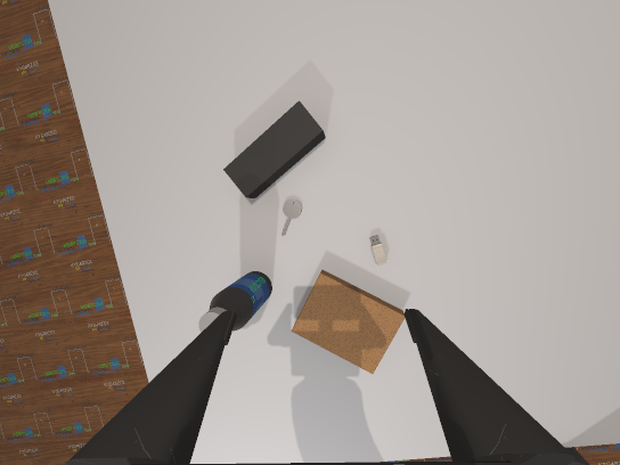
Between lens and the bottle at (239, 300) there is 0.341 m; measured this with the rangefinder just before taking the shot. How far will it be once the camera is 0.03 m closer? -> Going by the figure you gave, it's 0.311 m.
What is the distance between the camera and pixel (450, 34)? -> Depth: 0.361 m.
